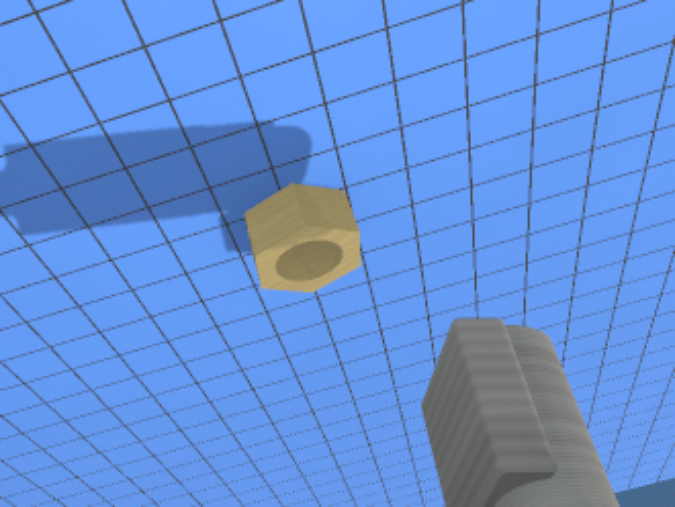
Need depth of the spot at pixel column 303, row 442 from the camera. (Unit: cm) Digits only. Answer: 24.2
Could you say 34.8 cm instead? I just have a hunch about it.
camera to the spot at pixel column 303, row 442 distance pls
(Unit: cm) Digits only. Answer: 24.2
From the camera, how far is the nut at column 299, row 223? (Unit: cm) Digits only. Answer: 13.7
